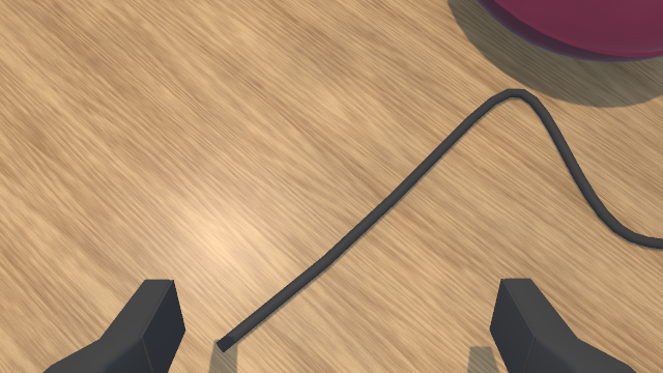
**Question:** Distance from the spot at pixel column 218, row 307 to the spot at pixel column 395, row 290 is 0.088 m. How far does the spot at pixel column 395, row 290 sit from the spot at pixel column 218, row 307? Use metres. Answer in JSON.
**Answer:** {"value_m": 0.088}

